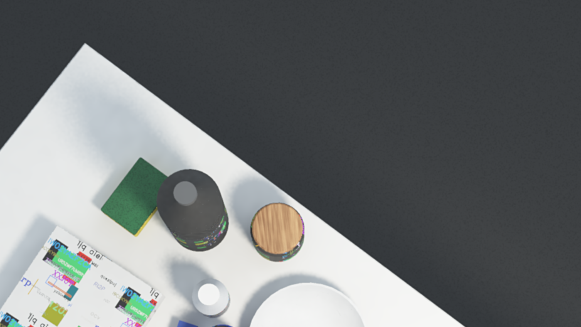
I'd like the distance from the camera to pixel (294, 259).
approx. 2.34 m

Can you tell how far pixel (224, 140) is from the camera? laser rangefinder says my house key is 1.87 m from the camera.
approx. 3.14 m

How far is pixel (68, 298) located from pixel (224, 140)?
approx. 0.92 m

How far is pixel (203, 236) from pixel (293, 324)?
approx. 0.24 m

